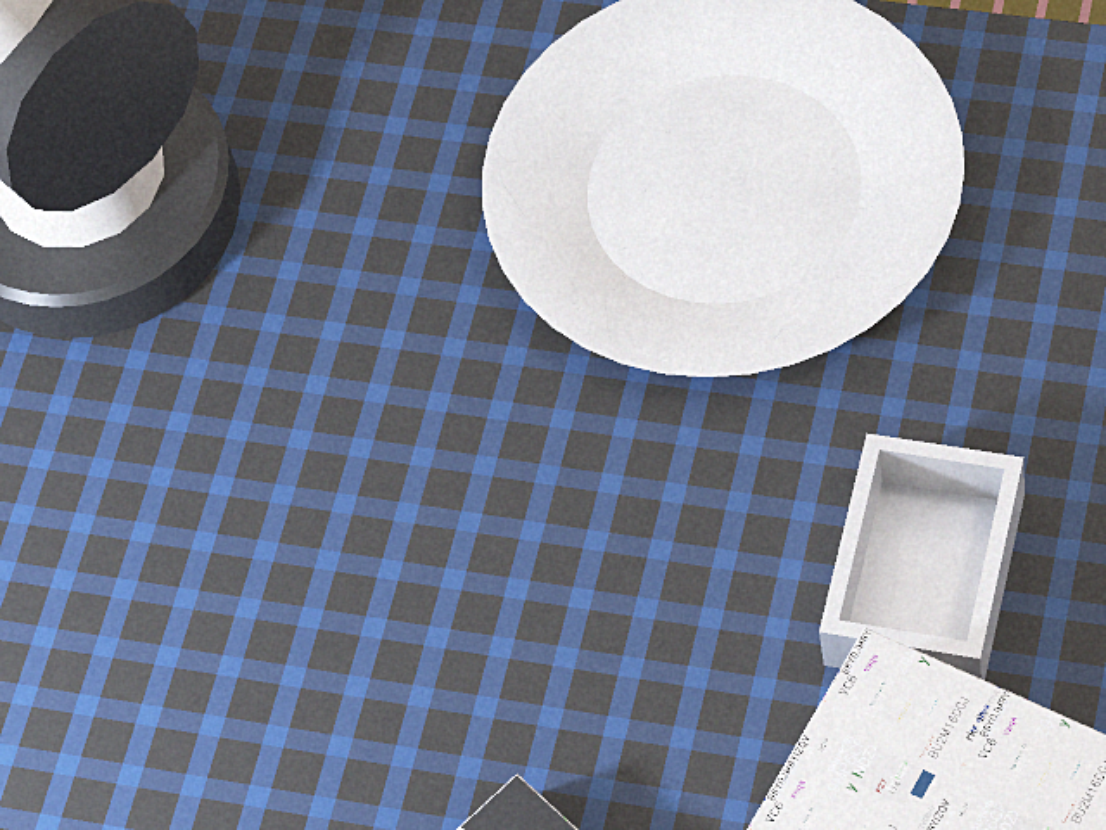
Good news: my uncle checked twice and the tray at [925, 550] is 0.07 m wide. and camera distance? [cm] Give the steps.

Actual size = 7.0 cm (from the question)
Edge pixels: (839, 543), (1005, 578)
Size in the image = √((1005 − 839)² + (578 − 543)²) = 170 px
Focal length ≈ 3620 px
Distance = focal length × actual size / size in the image = 3620 × 7.0 / 170 = 149.1 cm
